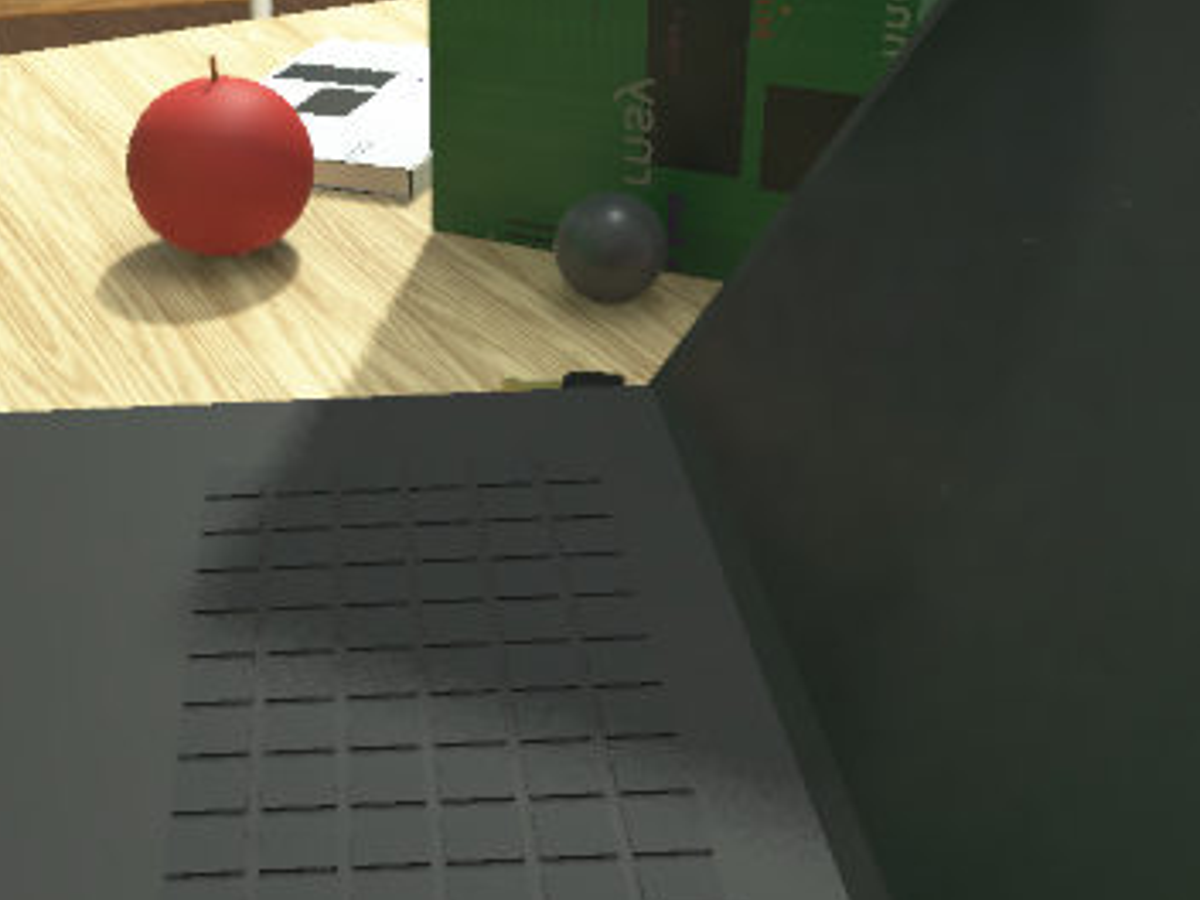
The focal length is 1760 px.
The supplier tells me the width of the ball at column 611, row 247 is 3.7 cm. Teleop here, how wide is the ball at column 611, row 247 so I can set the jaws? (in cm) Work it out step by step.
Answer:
True span ≈ 3.7 cm (as stated)
So the width is 3.7 cm.
